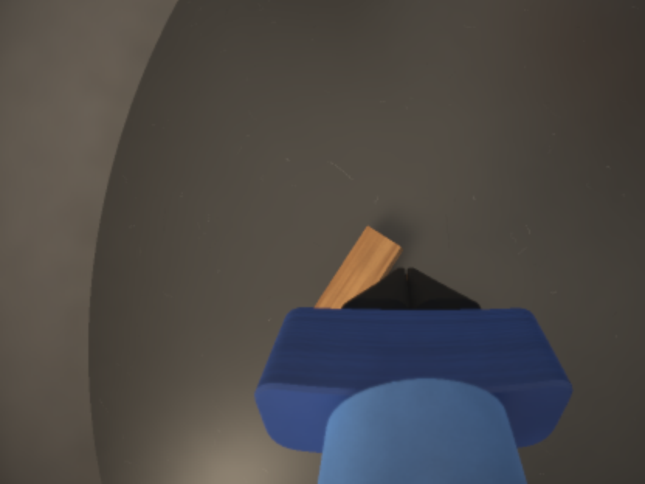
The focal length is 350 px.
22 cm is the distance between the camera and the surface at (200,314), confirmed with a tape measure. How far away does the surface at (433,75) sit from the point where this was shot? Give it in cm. Depth: 19.4 cm.
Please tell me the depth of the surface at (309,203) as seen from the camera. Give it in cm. That's 20.6 cm.
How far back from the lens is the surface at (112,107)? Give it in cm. It's 39.3 cm away.
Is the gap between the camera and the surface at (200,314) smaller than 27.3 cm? yep
